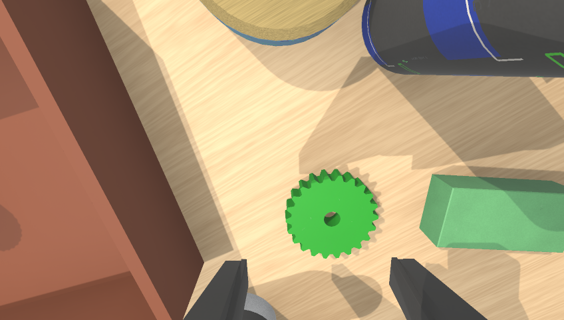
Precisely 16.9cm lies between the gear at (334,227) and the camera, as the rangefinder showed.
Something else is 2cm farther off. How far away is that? 18.9cm.
